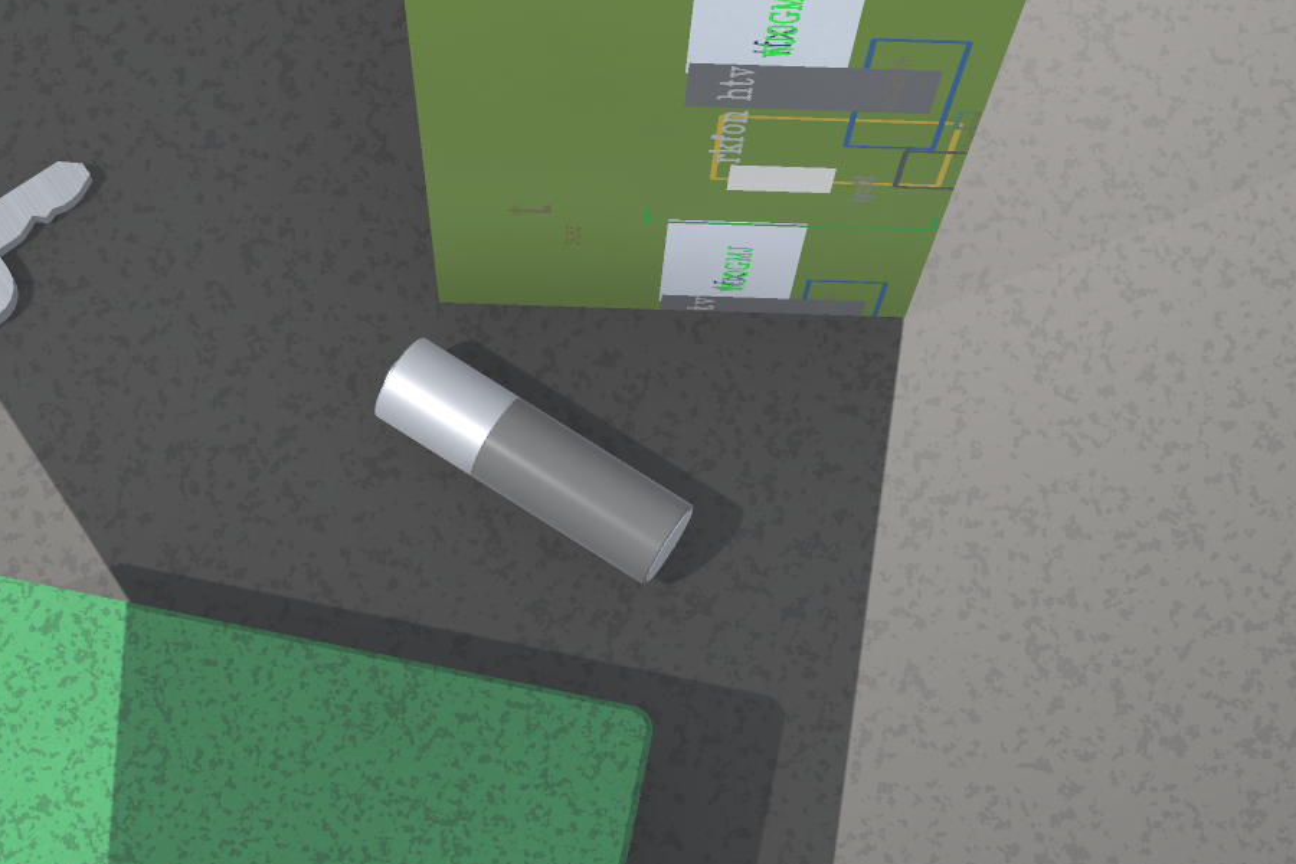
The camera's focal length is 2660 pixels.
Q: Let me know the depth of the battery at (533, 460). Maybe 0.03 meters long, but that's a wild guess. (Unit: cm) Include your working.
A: True size: about 5.1 cm
Edge pixels: (388, 370), (673, 548)
Apparent size = sqrt((673 - 388)^2 + (548 - 370)^2) = 336 px
Depth = focal length * true size / apparent size = 2660 * 5.1 / 336 = 40.4 cm
